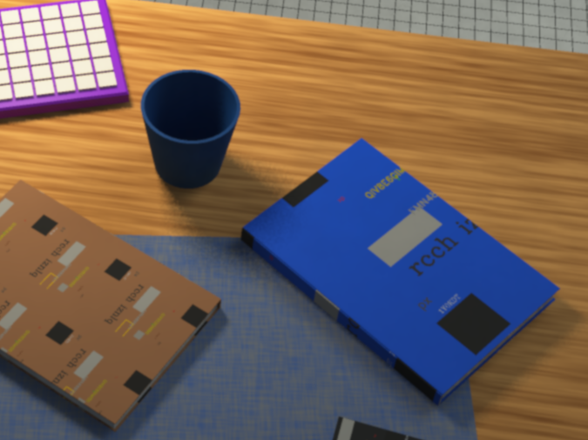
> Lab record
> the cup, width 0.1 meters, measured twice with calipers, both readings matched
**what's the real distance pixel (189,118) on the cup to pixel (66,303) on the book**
0.266 meters

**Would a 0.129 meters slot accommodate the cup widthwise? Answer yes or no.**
yes

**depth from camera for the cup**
1.54 meters

